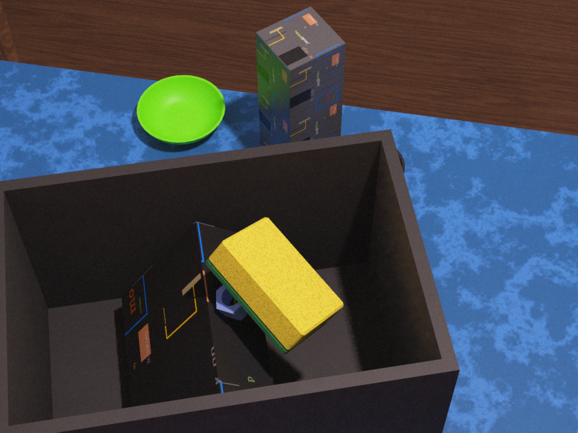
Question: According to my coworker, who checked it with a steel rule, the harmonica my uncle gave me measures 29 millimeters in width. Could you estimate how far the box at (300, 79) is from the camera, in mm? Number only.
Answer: 1130

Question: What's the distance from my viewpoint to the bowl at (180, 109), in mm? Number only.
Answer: 1332

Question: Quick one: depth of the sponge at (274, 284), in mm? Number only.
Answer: 952

